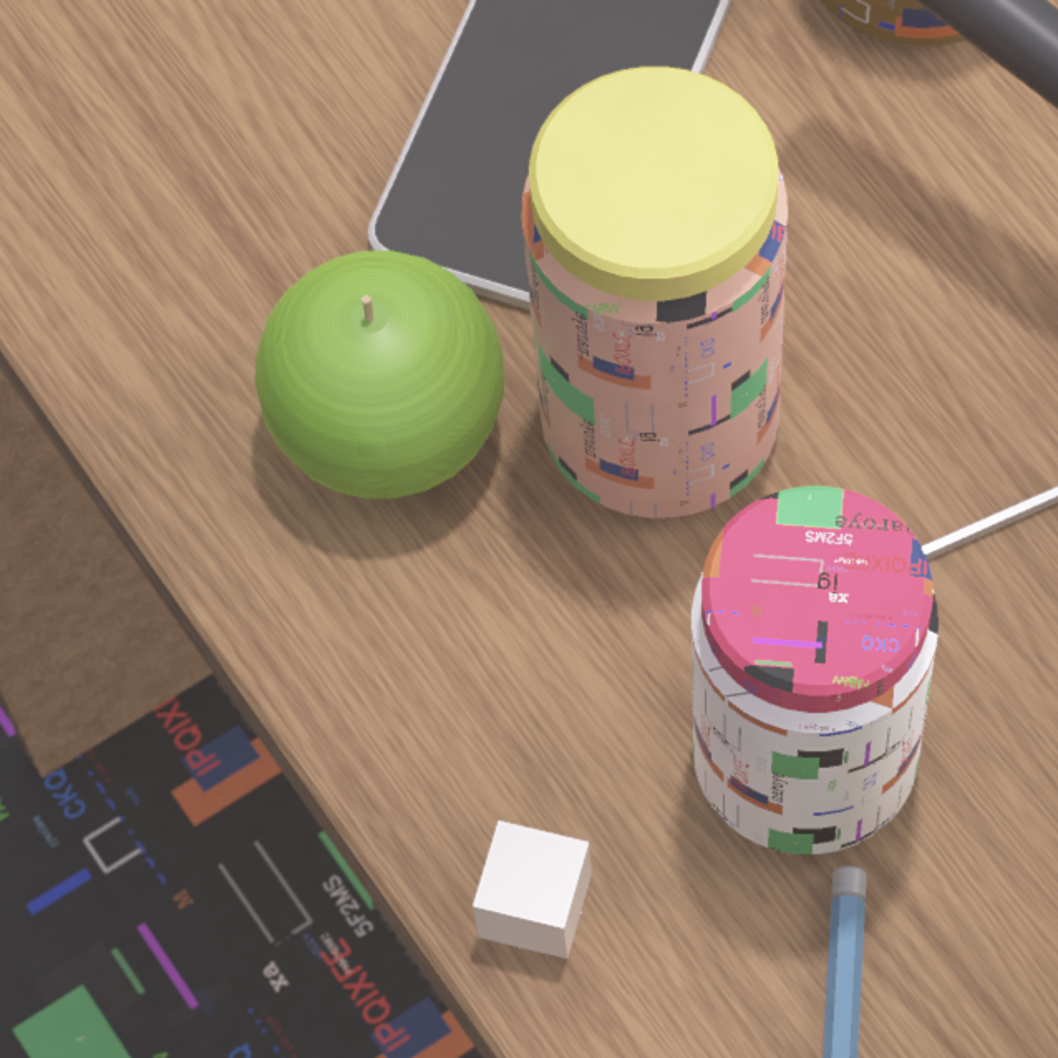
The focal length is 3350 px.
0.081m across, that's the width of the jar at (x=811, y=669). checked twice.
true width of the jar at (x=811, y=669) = 0.081m
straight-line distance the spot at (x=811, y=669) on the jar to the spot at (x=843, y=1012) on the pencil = 0.157m
